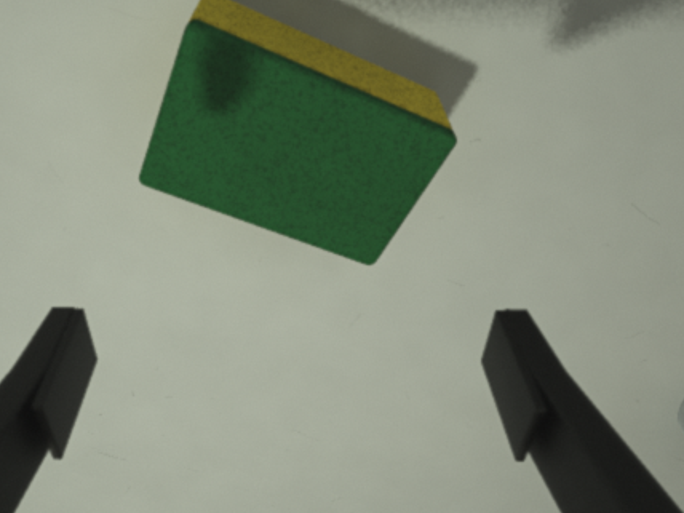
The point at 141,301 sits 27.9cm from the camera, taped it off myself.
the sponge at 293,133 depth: 18.6cm.
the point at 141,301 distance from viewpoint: 27.9cm.
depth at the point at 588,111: 22.9cm.
